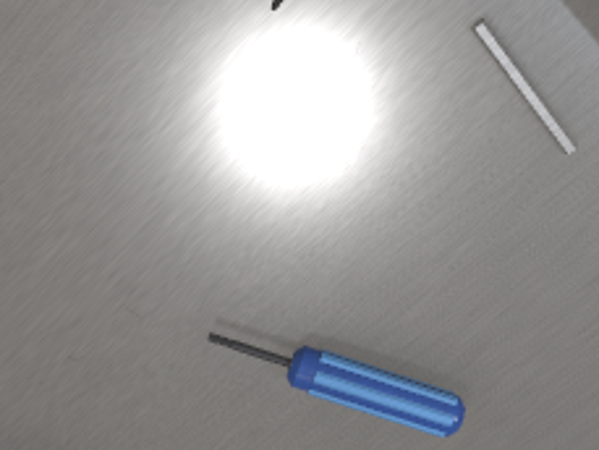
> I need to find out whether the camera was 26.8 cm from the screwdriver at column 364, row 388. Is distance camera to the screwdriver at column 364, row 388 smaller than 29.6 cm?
no
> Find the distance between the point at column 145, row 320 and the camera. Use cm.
approximately 37.3 cm
